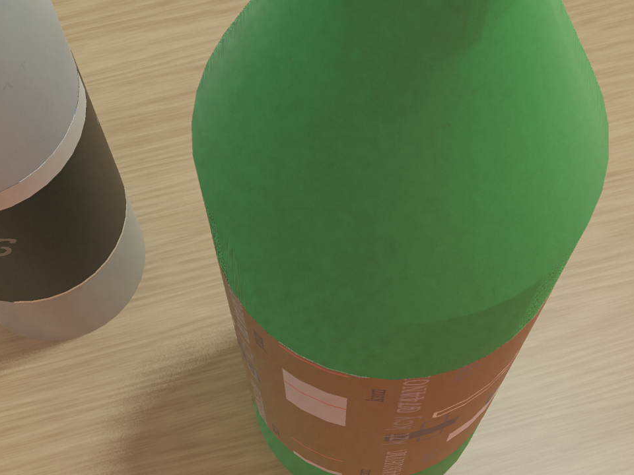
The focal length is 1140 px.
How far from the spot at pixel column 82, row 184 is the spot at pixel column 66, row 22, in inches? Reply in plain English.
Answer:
The distance is about 5.7 inches.
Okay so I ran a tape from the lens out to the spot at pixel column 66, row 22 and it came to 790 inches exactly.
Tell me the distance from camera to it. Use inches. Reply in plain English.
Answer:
About 17.1 inches, going by the photo. Is 790 inches a typo?
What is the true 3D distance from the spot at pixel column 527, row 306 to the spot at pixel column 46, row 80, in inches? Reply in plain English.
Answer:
roughly 5 inches
